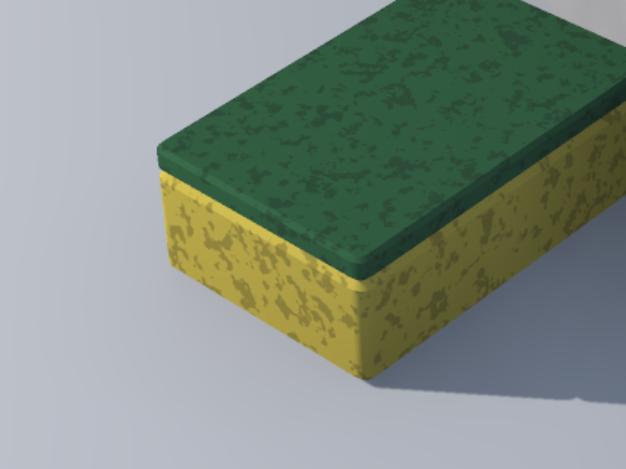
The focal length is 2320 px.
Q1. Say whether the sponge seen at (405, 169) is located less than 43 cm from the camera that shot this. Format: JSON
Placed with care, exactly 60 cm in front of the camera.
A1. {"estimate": false}

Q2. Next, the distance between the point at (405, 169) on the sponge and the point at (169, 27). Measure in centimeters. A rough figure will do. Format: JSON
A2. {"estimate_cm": 16}

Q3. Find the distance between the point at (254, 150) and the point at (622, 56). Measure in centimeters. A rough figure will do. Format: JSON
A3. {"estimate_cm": 11}

